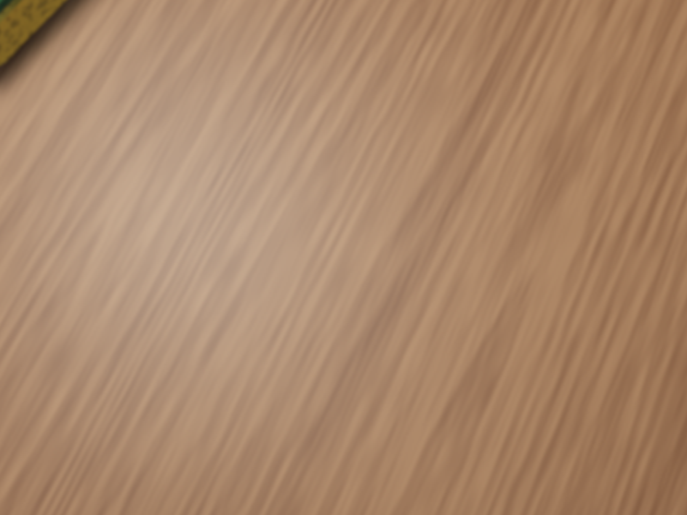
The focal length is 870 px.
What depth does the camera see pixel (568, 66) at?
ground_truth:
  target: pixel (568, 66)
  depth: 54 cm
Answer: 54 cm.
